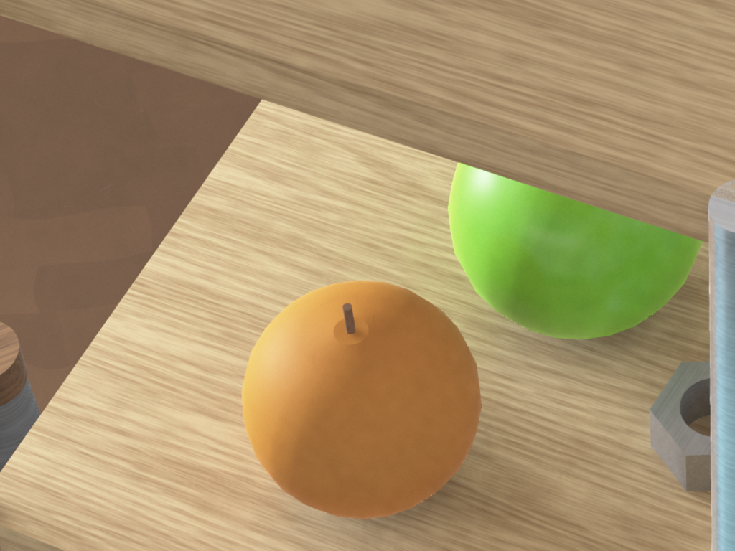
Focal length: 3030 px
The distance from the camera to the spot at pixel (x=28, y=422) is 1.156 metres.
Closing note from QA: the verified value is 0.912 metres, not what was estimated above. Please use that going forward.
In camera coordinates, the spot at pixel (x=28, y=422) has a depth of 0.912 metres.
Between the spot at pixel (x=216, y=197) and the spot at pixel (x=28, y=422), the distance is 0.208 metres.
